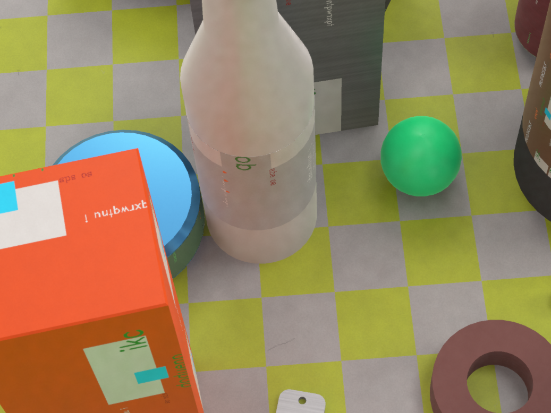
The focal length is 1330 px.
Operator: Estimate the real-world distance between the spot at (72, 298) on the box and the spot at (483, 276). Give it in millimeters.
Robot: 294
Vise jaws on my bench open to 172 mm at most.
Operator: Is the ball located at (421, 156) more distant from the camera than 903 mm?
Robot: Nope.
